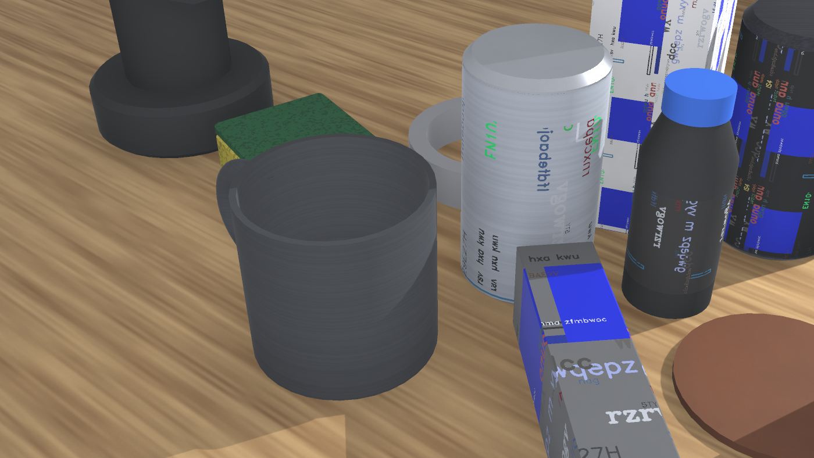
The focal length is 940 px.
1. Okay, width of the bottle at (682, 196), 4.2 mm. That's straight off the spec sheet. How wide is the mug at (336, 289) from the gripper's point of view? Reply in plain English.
Probably around 8.4 cm.
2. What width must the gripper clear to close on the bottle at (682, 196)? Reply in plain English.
Roughly 4.2 cm. The 4.2 mm figure must have the wrong number or unit.
